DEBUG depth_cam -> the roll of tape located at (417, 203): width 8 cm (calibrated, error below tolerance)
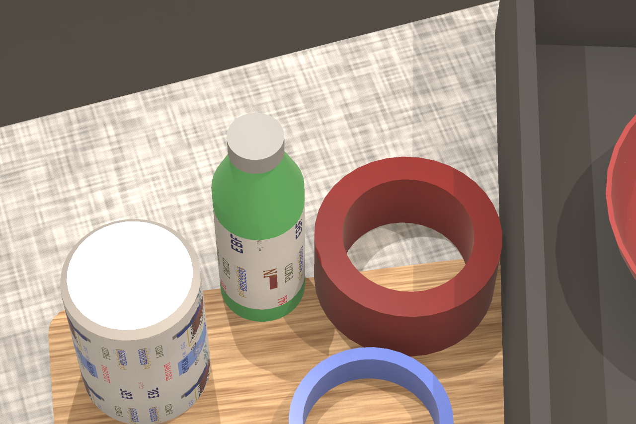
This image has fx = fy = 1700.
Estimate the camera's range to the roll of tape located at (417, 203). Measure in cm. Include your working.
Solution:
Real span ≈ 8.0 cm (given)
Edges: (314, 238), (497, 272)
Span in pixels = √((497 - 314)² + (272 - 238)²) = 186 px
Distance = focal length × real span / span in pixels = 1700 × 8.0 / 186 = 73.1 cm
